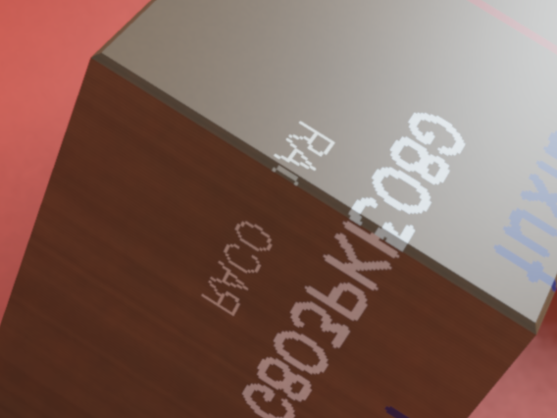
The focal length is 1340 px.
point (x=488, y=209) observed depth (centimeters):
15.9
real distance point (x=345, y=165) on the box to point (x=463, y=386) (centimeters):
3
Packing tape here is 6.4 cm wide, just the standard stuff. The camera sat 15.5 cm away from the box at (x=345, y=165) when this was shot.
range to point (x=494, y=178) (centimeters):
16.2
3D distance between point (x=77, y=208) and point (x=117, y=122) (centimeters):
1.7
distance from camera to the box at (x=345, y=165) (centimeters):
15.5
